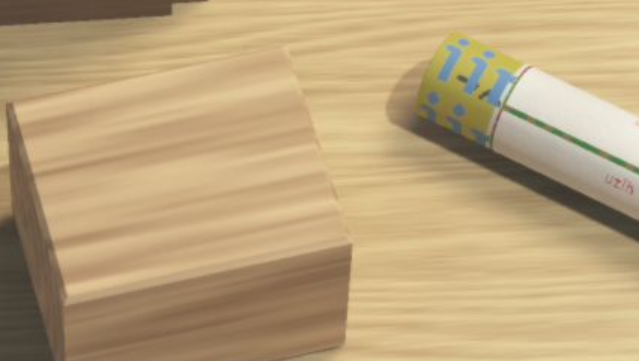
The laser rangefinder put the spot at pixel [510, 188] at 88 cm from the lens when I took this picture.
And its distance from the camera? 88 cm.
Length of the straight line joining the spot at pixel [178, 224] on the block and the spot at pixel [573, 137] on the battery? 10.1 cm.
